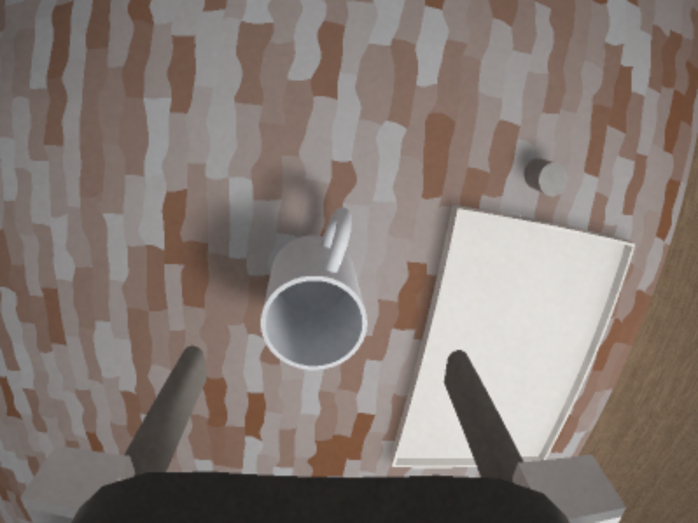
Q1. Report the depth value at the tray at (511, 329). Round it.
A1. The depth is 40 centimetres.

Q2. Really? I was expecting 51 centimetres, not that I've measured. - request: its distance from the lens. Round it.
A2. About 40 centimetres from the camera.

